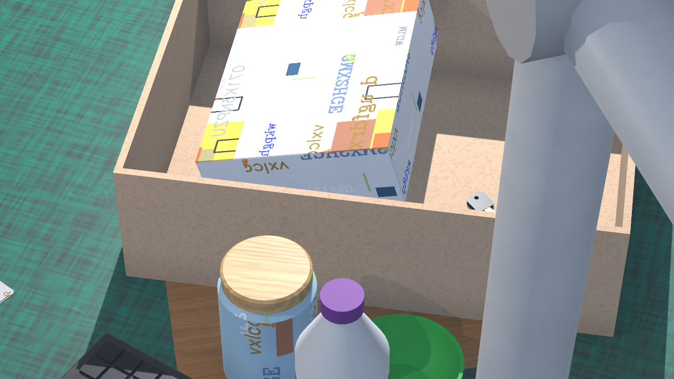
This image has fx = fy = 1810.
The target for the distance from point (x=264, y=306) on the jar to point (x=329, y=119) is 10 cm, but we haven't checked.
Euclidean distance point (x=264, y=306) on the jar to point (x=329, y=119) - 21 cm.
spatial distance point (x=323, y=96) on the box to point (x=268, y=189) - 13 cm.
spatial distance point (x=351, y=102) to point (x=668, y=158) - 79 cm.
